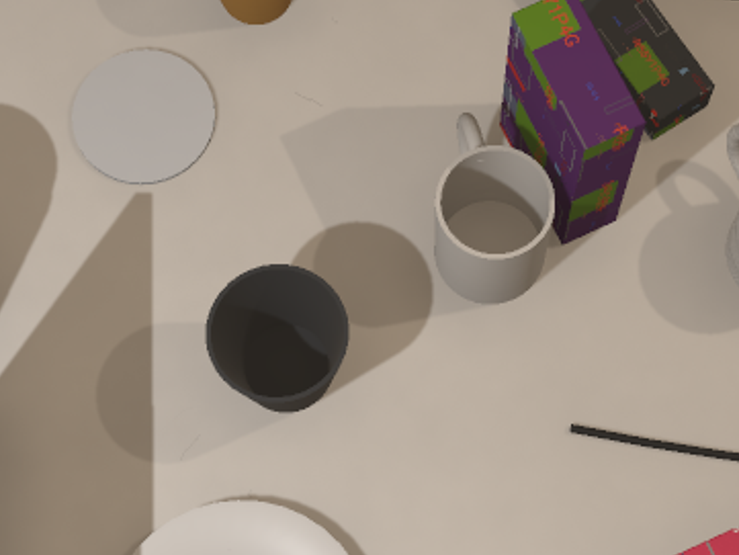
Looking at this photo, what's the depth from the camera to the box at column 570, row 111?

106.1cm.

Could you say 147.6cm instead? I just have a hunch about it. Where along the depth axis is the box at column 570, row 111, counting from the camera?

106.1cm.

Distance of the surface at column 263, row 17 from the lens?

125.4cm.

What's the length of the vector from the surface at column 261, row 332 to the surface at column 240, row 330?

2.8cm.

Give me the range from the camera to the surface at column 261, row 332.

120.4cm.

